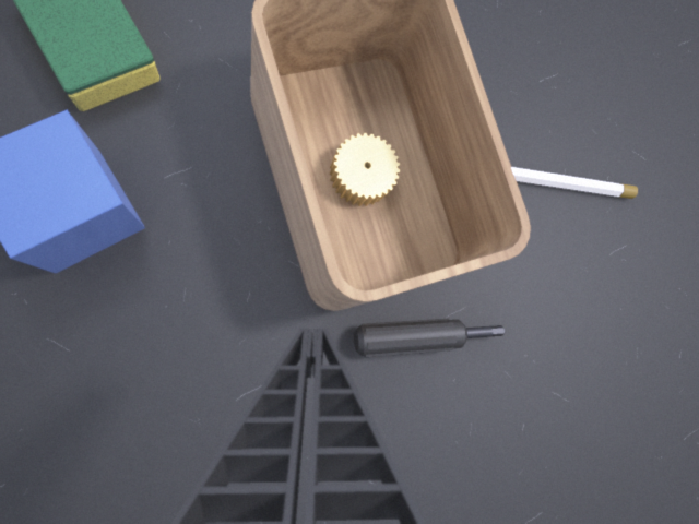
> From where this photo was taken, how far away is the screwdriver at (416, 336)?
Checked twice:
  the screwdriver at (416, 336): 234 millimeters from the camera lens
234 millimeters
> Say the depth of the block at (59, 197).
183 millimeters
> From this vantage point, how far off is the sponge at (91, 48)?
217 millimeters
